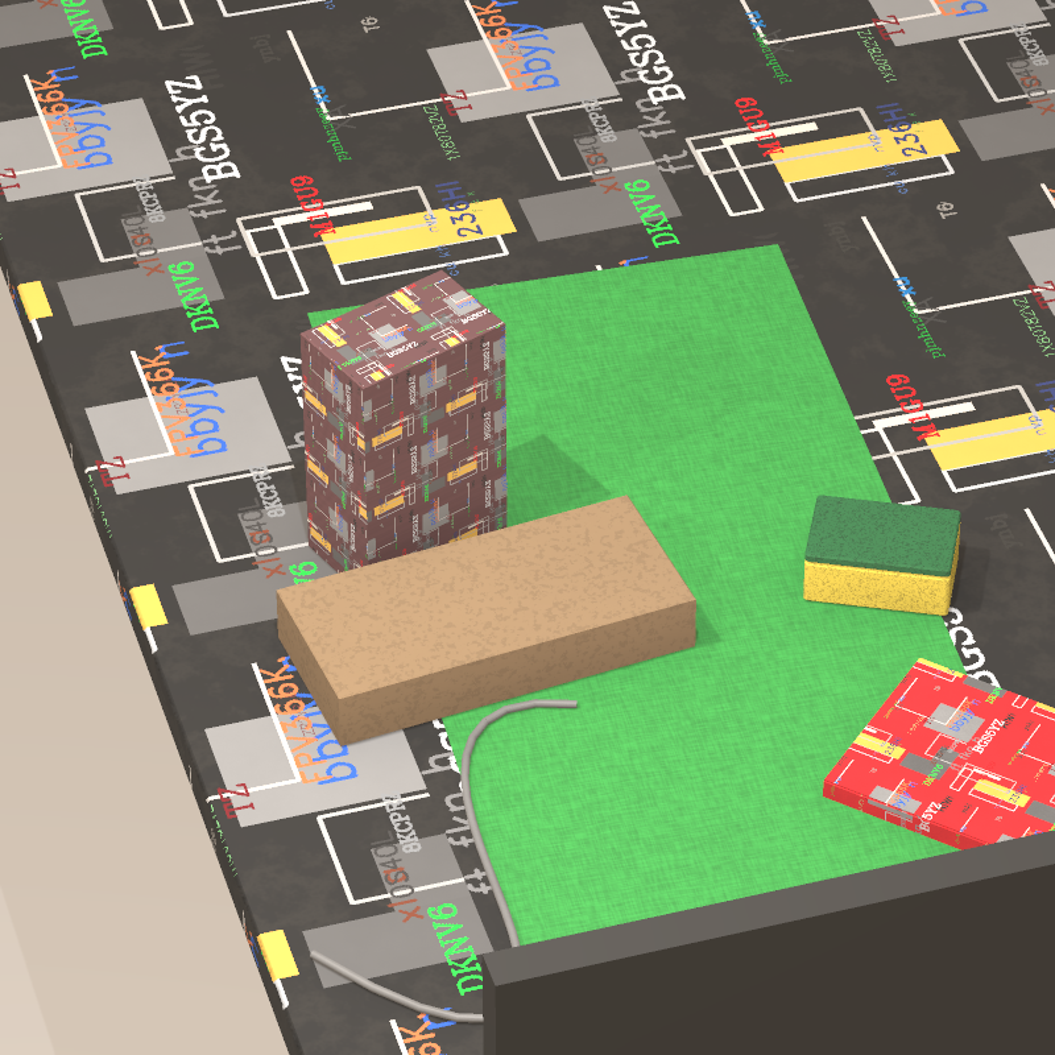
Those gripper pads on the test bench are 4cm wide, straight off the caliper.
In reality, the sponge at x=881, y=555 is 9cm wide.
